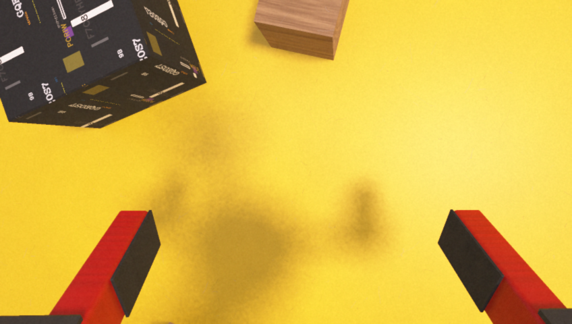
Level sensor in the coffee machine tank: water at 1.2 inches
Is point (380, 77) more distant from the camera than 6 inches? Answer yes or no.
Yes
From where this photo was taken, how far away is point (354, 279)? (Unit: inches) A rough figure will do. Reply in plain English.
It's about 8 inches away.
